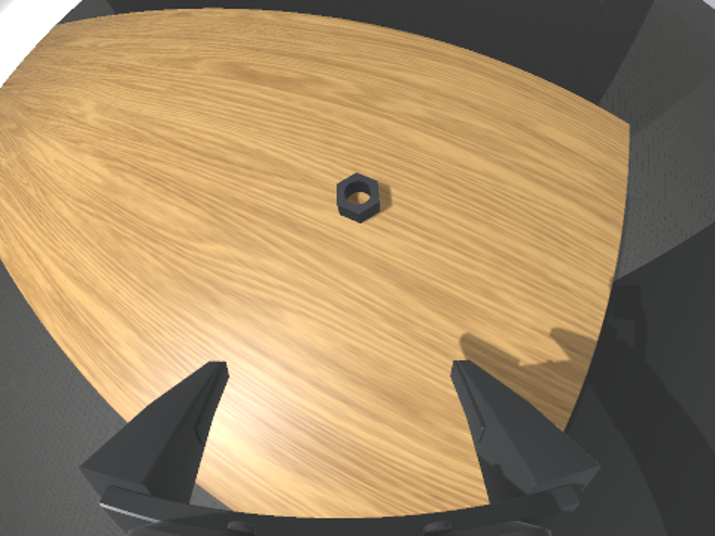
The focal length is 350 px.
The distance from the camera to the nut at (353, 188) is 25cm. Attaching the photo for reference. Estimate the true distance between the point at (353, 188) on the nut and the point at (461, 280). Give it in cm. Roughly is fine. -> It comes to 10cm.
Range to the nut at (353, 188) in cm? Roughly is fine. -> From what you told me, 25cm.
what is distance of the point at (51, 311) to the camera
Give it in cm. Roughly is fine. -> The depth is 25cm.
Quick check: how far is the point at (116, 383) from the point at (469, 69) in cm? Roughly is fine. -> I get 42cm.
